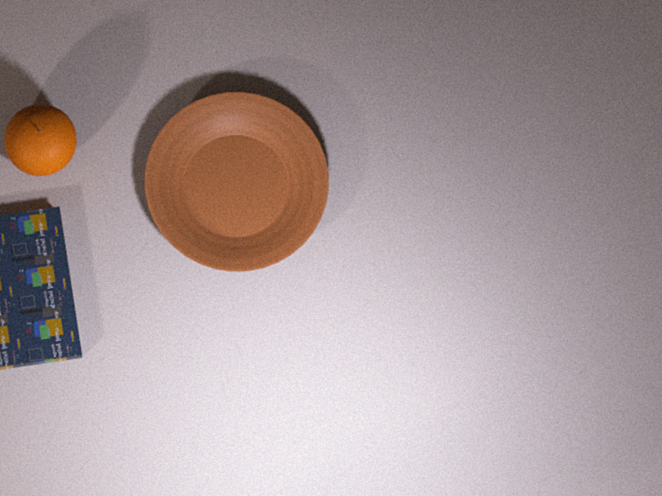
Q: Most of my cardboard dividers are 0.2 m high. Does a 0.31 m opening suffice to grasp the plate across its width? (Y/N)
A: Y
